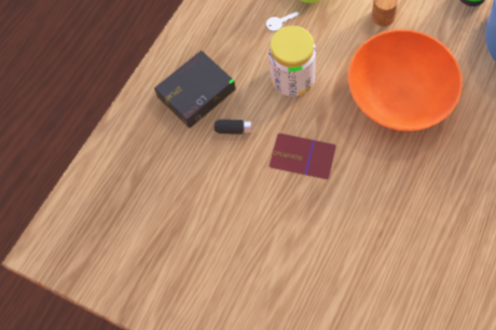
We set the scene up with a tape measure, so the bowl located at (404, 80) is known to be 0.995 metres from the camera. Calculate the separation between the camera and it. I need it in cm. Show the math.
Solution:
Distance from the camera: about 99.5 cm, as given
So the depth is 99.5 cm.
